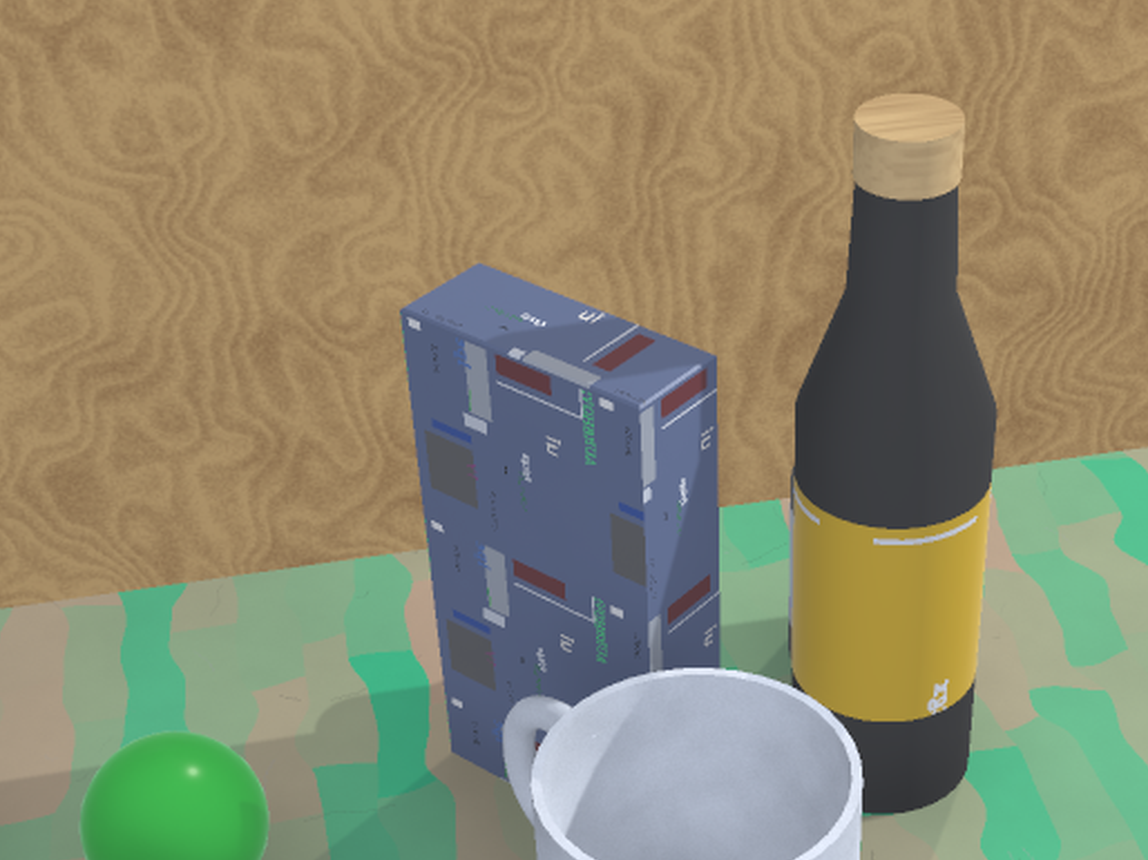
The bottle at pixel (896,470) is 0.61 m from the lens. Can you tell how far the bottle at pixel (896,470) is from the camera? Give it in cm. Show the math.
Depth = 61.0 cm, as given
There's nothing to calculate: the depth is 61.0 cm.
